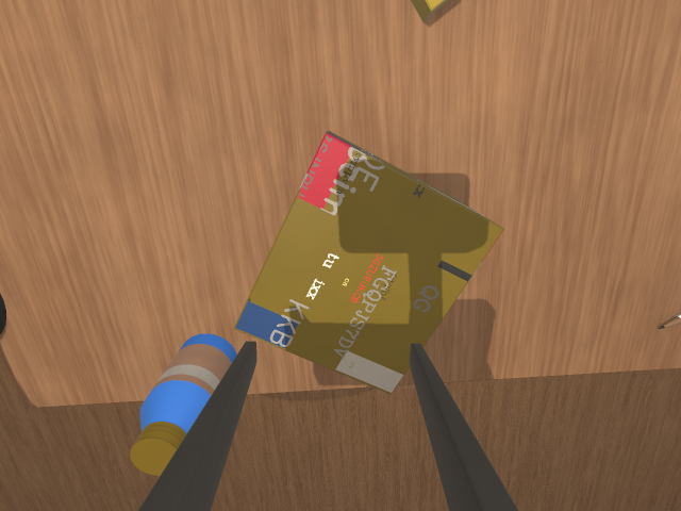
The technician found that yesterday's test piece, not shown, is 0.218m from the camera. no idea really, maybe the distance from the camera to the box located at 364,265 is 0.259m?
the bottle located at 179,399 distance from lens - 0.235m
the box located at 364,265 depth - 0.198m
